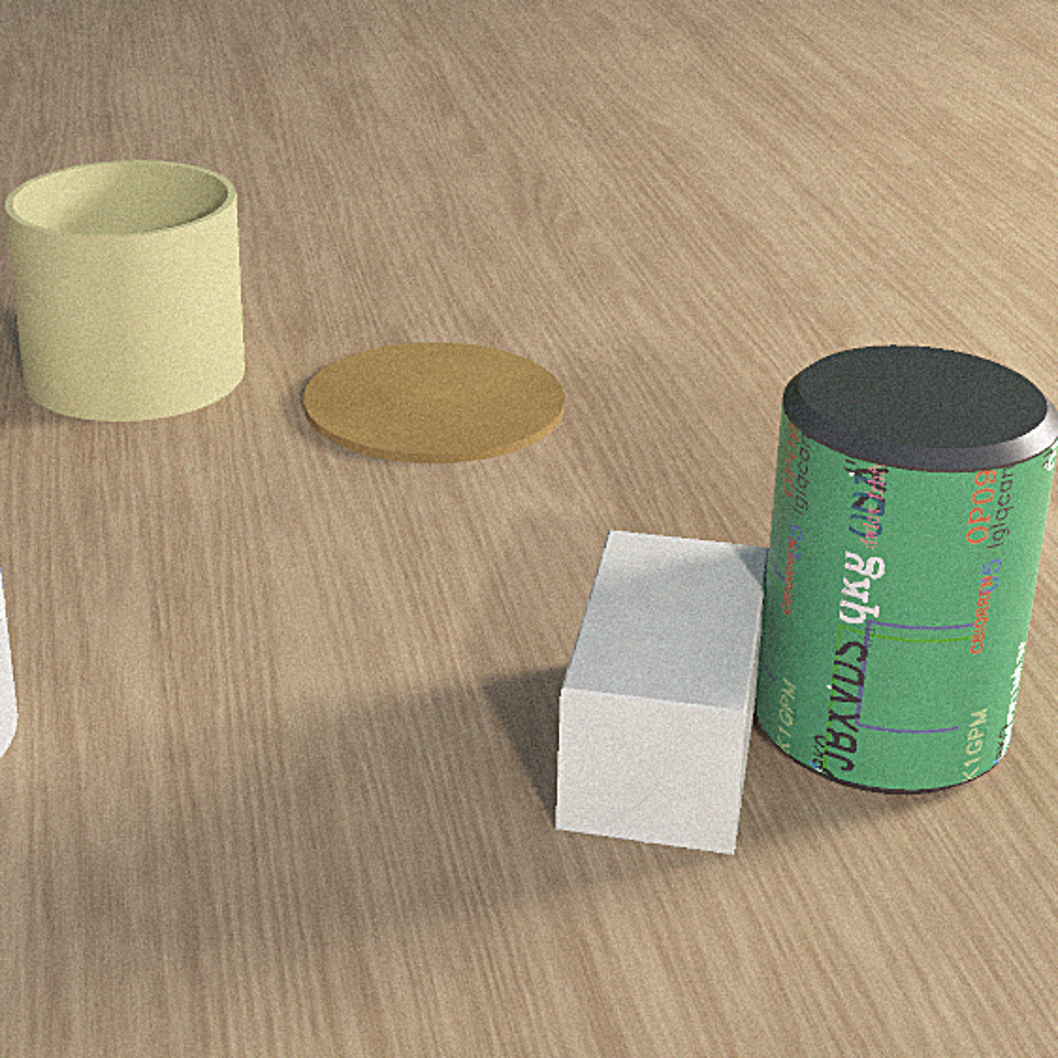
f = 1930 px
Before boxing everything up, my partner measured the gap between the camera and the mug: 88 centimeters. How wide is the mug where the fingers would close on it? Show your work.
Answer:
Depth: about 88.0 cm (your figure)
Opposite edges: (16, 296), (239, 285)
Apparent span = sqrt((239 - 16)^2 + (296 - 285)^2) = 223 px
Actual span = depth * apparent span / focal length = 88.0 * 223 / 1930 = 10.2 cm
